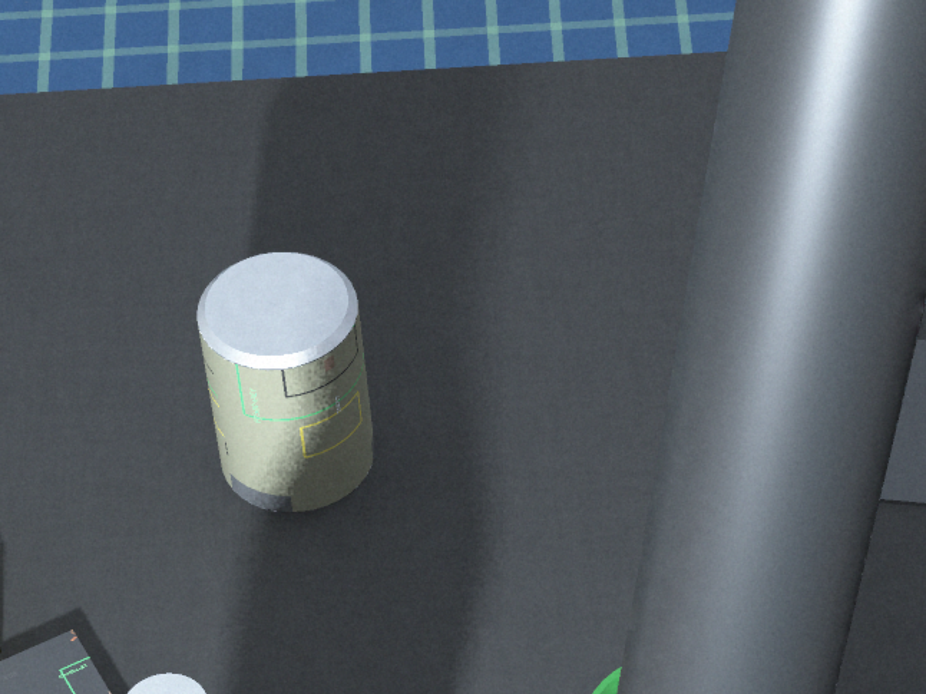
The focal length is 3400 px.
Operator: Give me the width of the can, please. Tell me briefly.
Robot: Roughly 7 cm.
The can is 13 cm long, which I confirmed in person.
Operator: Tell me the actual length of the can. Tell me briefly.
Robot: According to the information above, 13 cm.
